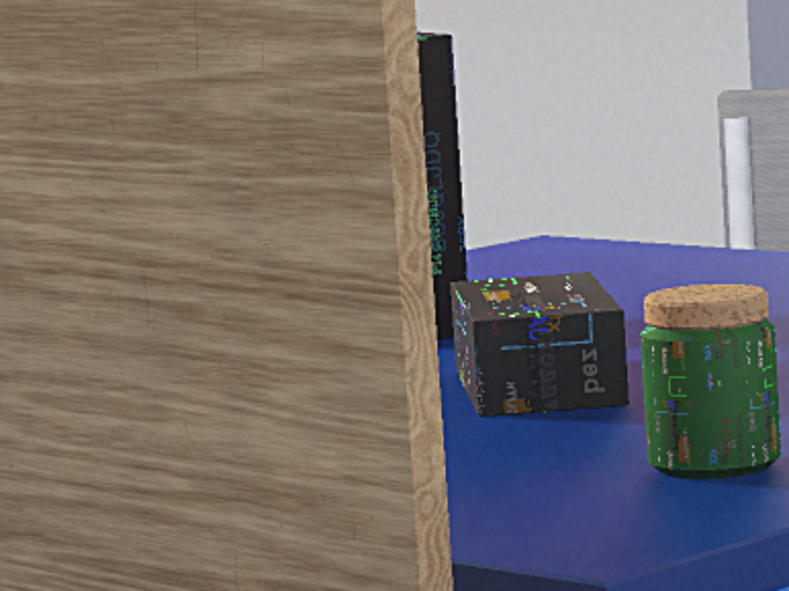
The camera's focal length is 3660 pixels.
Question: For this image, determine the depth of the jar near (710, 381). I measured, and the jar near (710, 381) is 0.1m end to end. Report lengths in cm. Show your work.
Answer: Physical span = 10.0 cm (your figure)
Opposite edges: (705, 284), (715, 476)
Span in the image = √((715 − 705)² + (476 − 284)²) = 192 px
Depth = focal length × physical span / span in the image = 3660 × 10.0 / 192 = 190.6 cm
